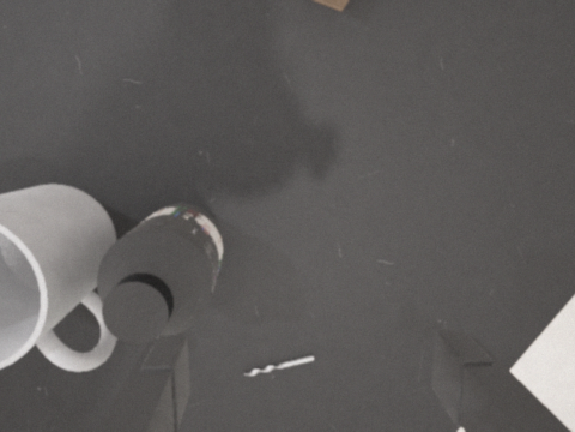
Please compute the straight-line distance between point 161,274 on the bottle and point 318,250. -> 14.3 centimetres
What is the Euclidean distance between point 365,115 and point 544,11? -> 14 centimetres
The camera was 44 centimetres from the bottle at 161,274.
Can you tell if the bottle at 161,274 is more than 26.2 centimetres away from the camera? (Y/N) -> Y
